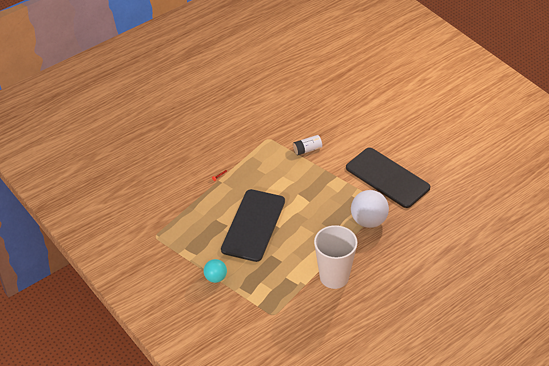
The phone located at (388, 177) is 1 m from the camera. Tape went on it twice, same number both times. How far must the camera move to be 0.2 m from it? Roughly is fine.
0.8 m

